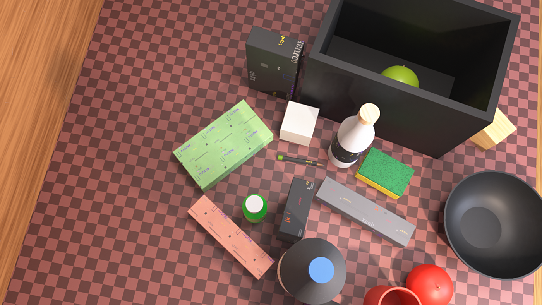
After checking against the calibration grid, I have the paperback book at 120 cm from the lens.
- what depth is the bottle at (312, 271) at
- About 51 cm.
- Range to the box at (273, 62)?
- About 76.3 cm.
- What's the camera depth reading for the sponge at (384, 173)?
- About 82.5 cm.
